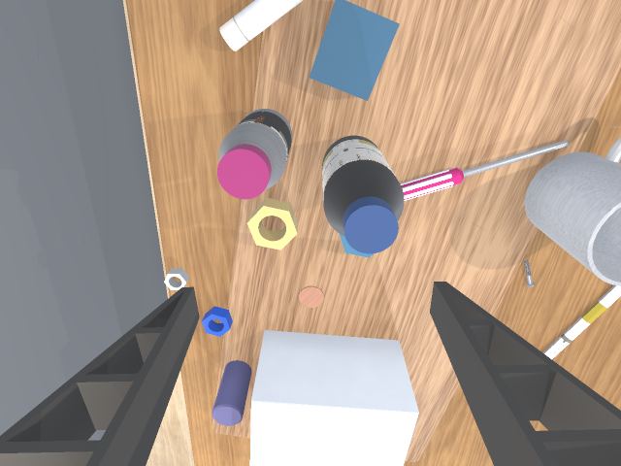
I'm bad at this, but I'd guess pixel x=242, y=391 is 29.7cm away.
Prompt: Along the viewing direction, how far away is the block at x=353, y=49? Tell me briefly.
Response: The depth of the block at x=353, y=49 is 26.1cm.

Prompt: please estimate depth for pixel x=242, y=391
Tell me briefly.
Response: The distance between the lens and pixel x=242, y=391 is 39.2cm.

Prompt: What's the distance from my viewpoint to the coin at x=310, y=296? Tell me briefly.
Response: Seen from the camera, the coin at x=310, y=296 lies at a depth of 38.4cm.

